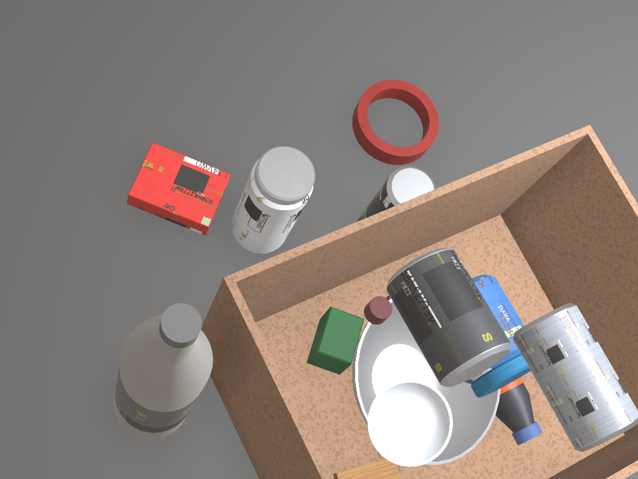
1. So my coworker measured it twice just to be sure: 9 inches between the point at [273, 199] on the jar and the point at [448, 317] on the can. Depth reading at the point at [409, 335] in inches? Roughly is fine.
about 47 inches
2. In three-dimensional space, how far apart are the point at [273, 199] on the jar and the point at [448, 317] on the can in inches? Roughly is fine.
9 inches
